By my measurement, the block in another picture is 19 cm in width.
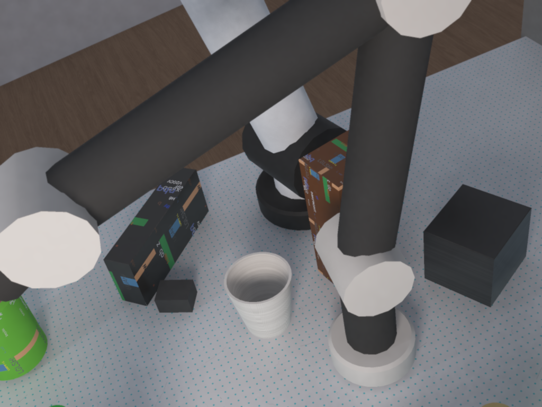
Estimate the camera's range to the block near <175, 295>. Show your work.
True size: about 5.0 cm
Edges: (155, 295), (196, 295)
Size in pixels = 196 - 155 = 41 px
Focal length: about 710 px
Distance = focal length * true size / size in pixels = 710 * 5.0 / 41 = 86.6 cm
